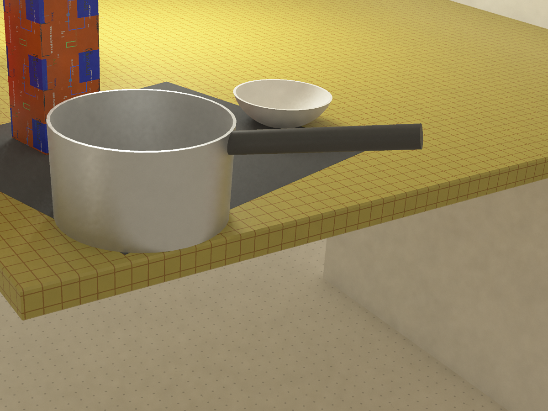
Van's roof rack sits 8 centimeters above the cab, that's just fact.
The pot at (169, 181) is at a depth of 74.9 centimeters.
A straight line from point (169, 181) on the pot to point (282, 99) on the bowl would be 42.1 centimeters long.
